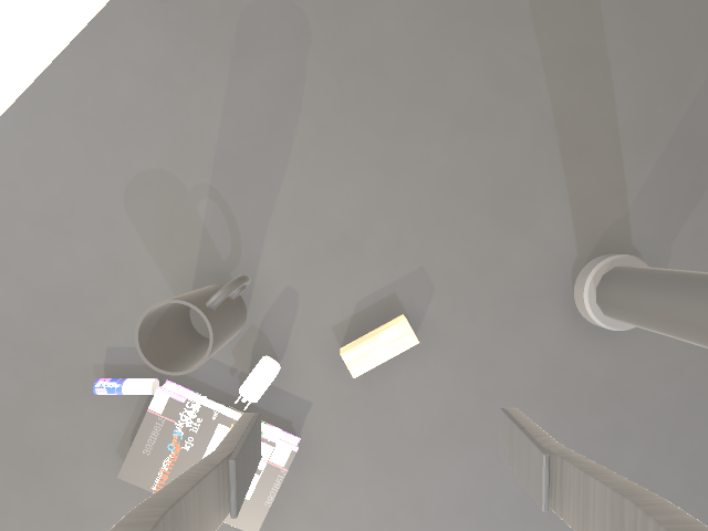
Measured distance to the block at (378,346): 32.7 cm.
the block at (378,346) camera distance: 32.7 cm
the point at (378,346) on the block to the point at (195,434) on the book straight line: 19.3 cm
